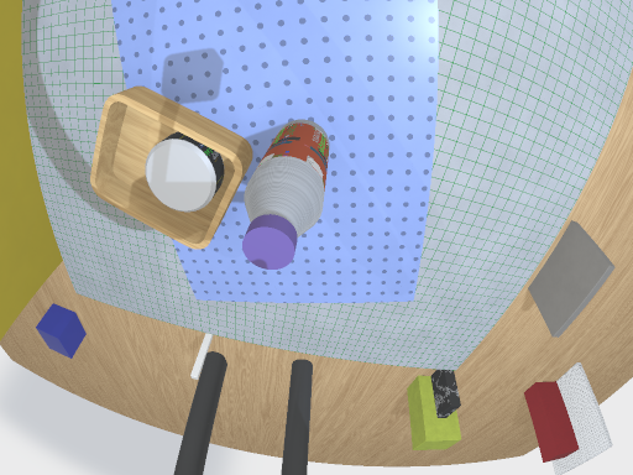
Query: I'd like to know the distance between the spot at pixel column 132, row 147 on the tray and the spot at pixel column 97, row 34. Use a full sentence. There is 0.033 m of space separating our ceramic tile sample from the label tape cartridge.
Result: Between the spot at pixel column 132, row 147 on the tray and the spot at pixel column 97, row 34, the distance is 0.146 m.
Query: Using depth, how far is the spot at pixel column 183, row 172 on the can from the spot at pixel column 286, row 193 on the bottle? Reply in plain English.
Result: Straight-line distance, the spot at pixel column 183, row 172 on the can to the spot at pixel column 286, row 193 on the bottle: 0.165 m.
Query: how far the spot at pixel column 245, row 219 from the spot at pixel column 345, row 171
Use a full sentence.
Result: Taking depth into account, the spot at pixel column 245, row 219 and the spot at pixel column 345, row 171 are 0.133 m apart.
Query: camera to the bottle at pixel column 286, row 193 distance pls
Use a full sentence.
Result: The bottle at pixel column 286, row 193 is at a depth of 0.193 m.
